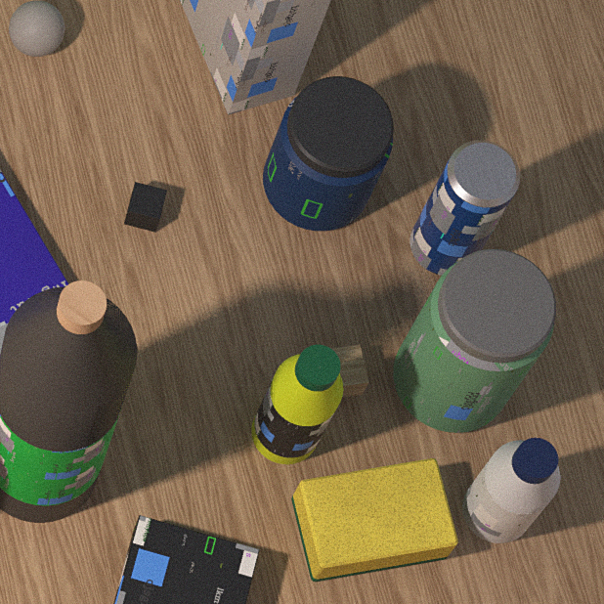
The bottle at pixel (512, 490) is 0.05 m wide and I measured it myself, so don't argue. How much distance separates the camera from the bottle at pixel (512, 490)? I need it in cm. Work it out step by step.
Physical size: about 5.0 cm (as stated)
Edges: (485, 466), (540, 511)
Apparent size = sqrt((540 - 485)^2 + (511 - 466)^2) = 71 px
Focal length: about 2810 px
Distance from the camera = focal length * physical size / apparent size = 2810 * 5.0 / 71 = 197.9 cm
